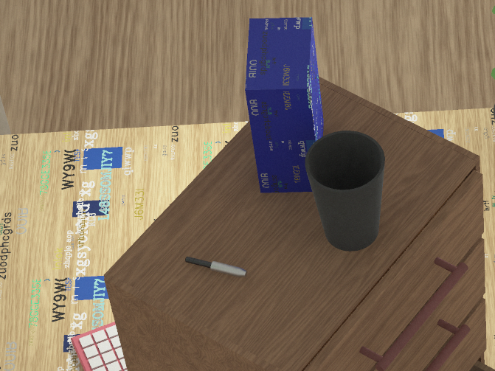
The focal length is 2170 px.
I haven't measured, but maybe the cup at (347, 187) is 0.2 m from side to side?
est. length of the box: 0.19 m.
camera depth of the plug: 2.26 m.
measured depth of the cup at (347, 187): 2.29 m.
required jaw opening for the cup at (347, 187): 0.07 m.
